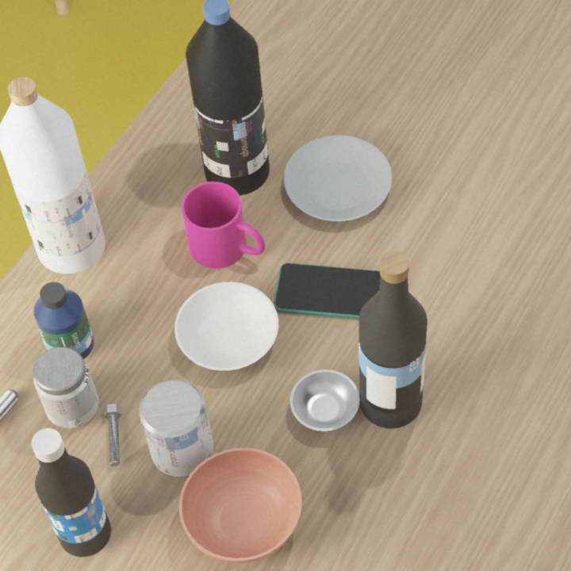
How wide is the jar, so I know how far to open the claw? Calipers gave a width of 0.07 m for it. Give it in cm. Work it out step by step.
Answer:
Actual size = 7.0 cm (given)
No estimate is needed, so the answer is 7.0 cm.
